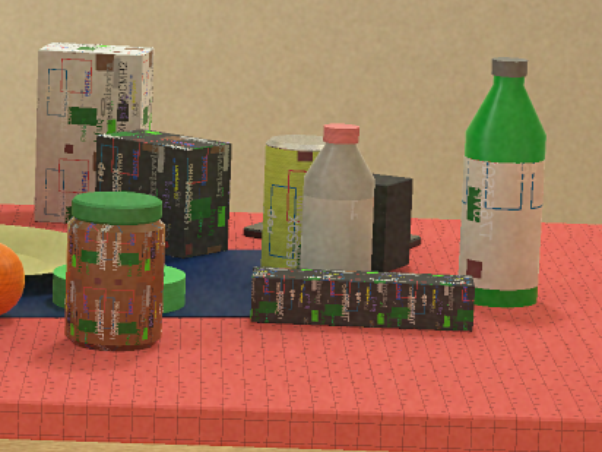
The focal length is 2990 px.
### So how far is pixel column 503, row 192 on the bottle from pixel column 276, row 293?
Around 0.23 meters.

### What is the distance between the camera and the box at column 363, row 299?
Estimated at 2.4 meters.

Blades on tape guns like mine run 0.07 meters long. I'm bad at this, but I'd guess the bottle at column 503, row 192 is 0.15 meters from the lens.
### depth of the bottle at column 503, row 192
2.49 meters or so.

